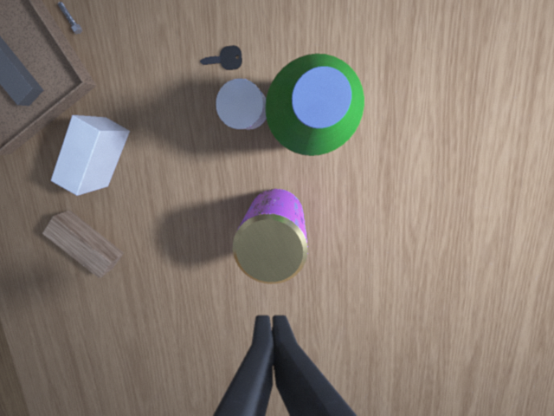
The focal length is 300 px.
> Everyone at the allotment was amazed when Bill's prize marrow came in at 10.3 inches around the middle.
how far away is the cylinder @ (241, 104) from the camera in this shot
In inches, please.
11 inches
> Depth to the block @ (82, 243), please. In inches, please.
14.3 inches
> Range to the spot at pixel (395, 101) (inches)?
13.3 inches
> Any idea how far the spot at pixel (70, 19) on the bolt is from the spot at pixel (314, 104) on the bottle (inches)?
13.6 inches
